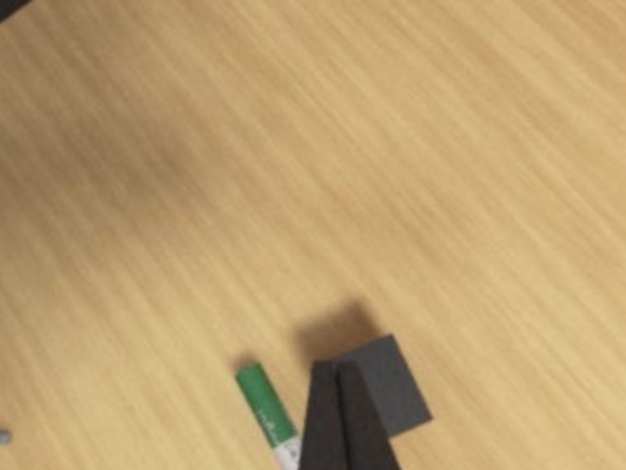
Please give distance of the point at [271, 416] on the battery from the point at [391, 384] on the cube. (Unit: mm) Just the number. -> 76
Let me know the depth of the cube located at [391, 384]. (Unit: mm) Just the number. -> 323
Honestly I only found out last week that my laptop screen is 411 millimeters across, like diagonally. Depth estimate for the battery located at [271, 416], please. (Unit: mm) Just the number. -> 353
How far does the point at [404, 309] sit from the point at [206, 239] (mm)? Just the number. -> 136
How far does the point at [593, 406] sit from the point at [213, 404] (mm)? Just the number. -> 221
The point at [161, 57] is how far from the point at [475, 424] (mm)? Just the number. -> 328
